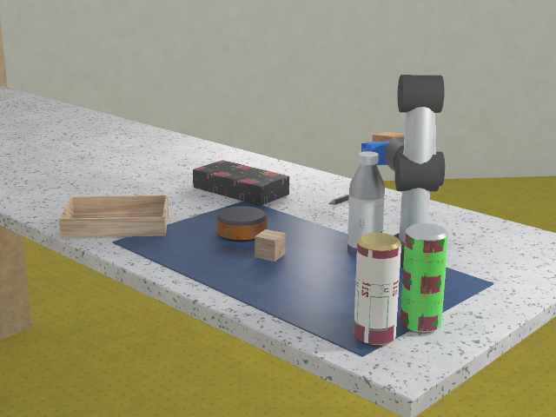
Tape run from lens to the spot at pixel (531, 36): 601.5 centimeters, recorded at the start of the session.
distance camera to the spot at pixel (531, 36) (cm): 601.5
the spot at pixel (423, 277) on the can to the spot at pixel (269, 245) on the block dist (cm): 43.6
